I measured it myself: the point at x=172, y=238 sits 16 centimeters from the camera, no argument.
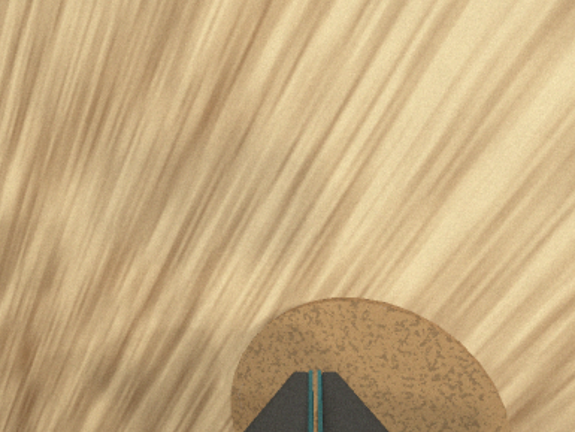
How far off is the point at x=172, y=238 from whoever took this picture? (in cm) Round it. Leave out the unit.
16
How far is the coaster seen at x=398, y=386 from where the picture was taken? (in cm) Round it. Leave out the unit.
13
